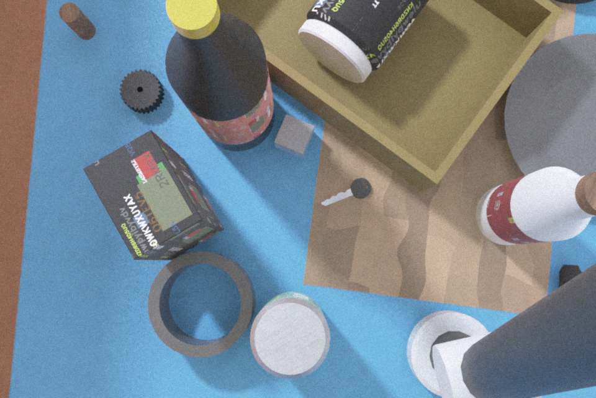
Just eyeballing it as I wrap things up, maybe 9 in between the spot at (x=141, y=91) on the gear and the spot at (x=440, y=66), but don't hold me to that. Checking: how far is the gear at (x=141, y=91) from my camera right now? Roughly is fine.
27 in

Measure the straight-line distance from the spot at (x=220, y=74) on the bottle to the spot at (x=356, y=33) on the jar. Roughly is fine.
7 in

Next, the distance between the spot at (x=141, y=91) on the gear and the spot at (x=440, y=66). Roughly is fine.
12 in

